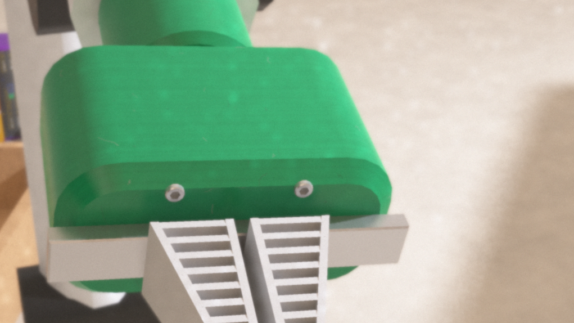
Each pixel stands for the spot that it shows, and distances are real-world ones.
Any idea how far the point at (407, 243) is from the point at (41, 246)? 19.9 inches.
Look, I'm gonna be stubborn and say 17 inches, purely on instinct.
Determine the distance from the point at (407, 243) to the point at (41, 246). 19.9 inches.
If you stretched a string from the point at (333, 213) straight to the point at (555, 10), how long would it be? 64.1 inches.
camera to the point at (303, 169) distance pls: 11.2 inches.
